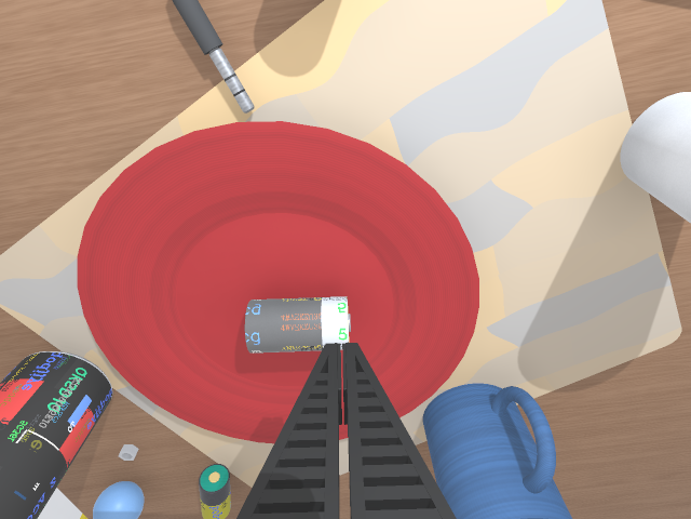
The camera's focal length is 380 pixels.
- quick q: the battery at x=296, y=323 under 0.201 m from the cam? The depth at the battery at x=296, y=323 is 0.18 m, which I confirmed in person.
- Yes
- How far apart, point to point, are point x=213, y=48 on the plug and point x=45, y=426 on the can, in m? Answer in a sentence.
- The 3D distance between point x=213, y=48 on the plug and point x=45, y=426 on the can comes to 0.192 m.
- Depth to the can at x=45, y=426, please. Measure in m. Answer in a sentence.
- Measured from the camera, the can at x=45, y=426 is 0.186 m away.
